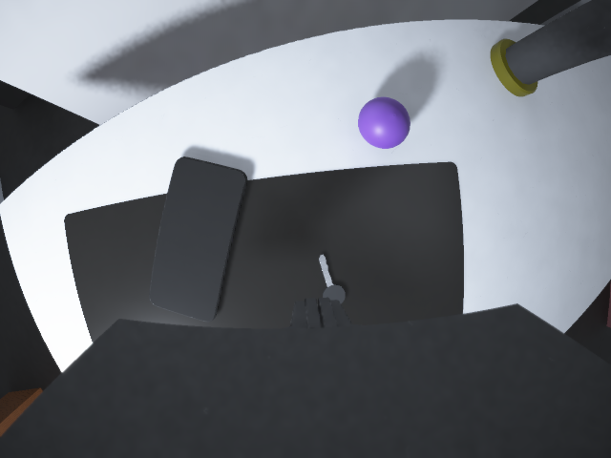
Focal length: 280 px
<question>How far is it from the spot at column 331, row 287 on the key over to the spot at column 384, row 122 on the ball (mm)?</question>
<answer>168</answer>
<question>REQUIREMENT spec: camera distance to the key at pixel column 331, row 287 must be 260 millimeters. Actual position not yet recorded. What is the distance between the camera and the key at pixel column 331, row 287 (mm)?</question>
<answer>282</answer>
